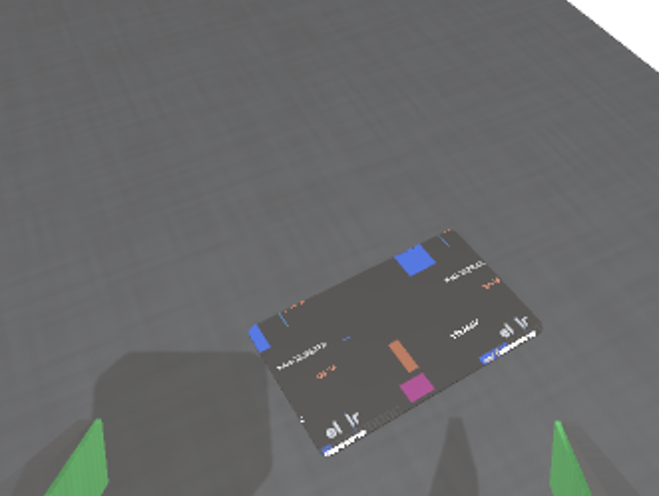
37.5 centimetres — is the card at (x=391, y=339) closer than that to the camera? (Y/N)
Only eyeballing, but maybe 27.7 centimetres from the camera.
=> Y.
